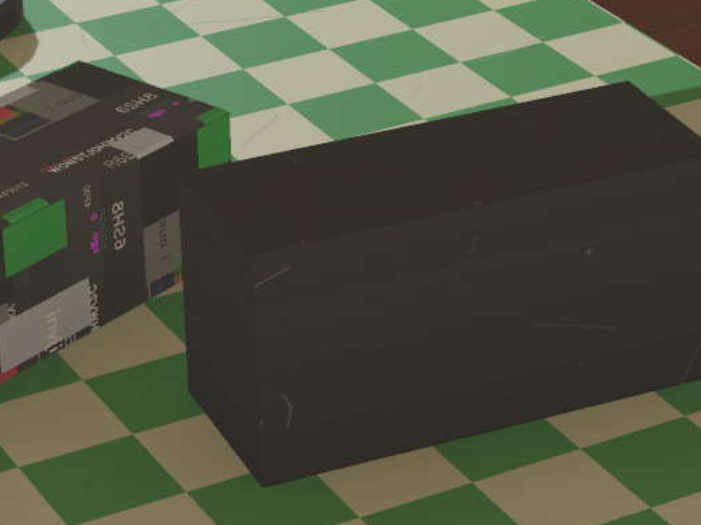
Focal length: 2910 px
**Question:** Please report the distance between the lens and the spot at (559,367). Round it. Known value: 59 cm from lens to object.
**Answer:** Depth: 59 cm.

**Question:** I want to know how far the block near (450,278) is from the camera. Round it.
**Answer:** 57 cm.

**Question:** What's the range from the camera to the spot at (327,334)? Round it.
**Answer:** 56 cm.

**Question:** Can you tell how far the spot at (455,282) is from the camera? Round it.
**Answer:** The camera is 57 cm from the spot at (455,282).

